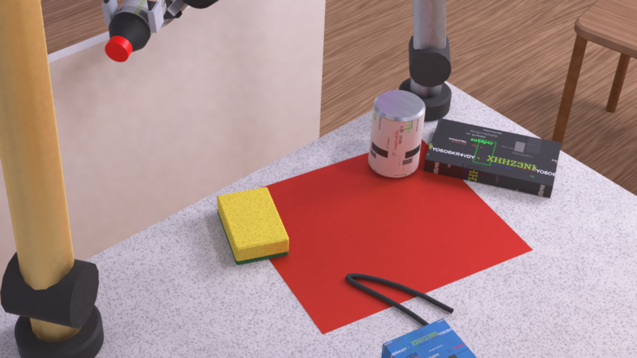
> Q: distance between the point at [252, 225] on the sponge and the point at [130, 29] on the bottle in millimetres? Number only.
305
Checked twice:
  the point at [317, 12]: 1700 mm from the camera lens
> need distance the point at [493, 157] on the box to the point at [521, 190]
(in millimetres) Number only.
60
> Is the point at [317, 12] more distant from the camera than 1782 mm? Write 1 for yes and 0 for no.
0
